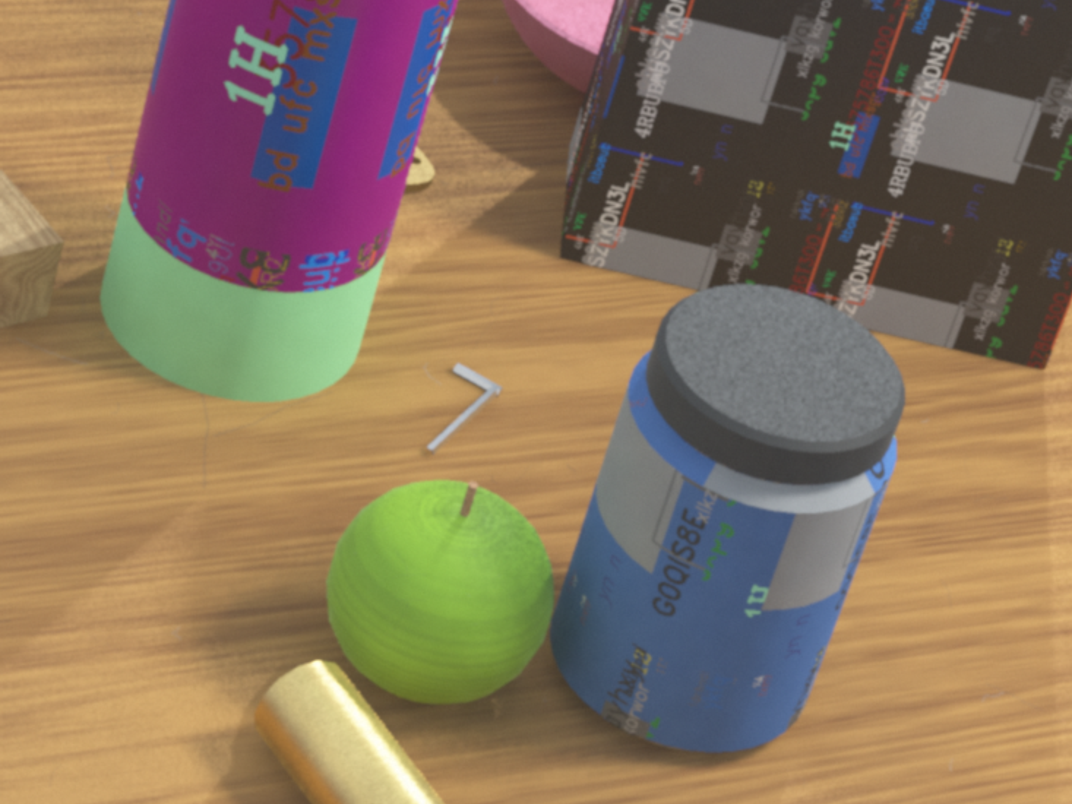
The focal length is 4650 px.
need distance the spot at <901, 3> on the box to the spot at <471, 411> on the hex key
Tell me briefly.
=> roughly 17 centimetres
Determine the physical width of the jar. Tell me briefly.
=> 7 centimetres, roughly.
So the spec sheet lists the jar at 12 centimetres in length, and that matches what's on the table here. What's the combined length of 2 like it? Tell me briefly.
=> That would be 24 centimetres.
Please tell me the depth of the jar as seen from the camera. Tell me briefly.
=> The camera is 114 centimetres from the jar.
